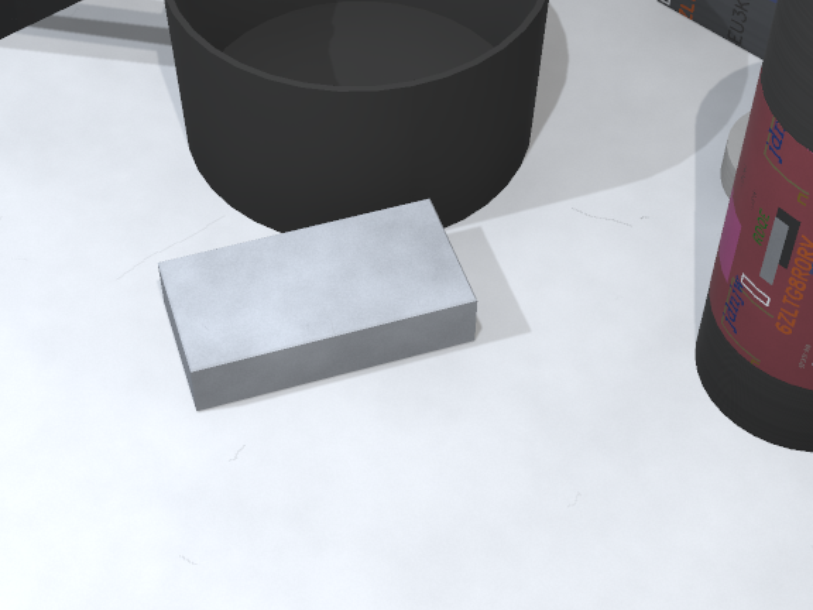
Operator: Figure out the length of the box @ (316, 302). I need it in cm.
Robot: 12.1
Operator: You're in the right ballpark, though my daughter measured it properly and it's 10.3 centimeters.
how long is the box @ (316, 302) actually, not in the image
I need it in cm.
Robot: 10.3
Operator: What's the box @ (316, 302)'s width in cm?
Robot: 5.5
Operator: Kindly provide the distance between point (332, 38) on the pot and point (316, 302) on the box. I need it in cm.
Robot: 16.2
